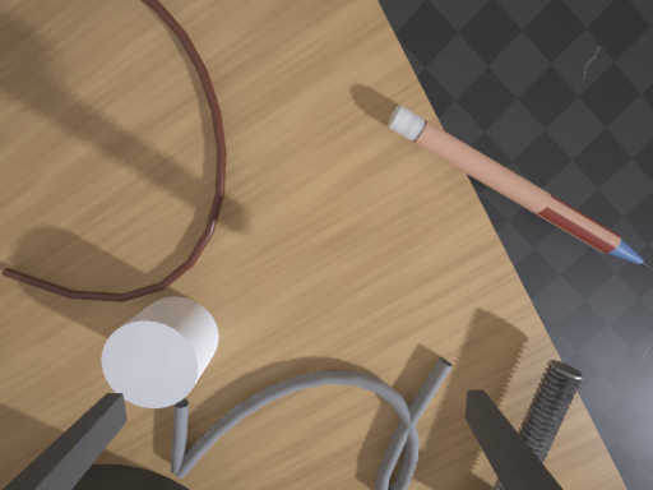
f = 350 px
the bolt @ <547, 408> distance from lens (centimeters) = 13.2
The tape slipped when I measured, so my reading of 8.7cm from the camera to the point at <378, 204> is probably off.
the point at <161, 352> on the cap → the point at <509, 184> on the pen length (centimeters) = 13.3
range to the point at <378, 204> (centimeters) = 13.1
